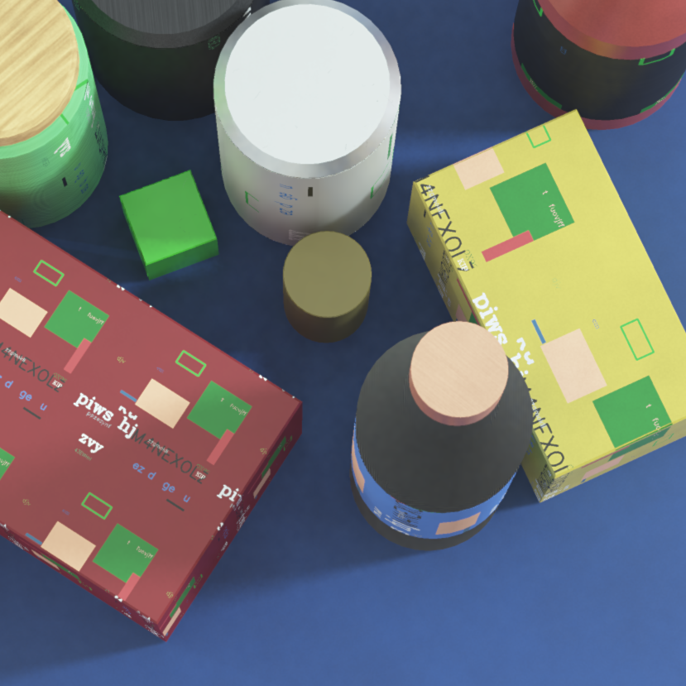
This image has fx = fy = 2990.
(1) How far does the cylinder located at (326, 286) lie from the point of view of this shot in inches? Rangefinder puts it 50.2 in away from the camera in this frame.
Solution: 50.2 in
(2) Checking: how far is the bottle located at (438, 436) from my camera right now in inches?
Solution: 43.5 in
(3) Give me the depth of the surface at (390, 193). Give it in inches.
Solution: 52.9 in
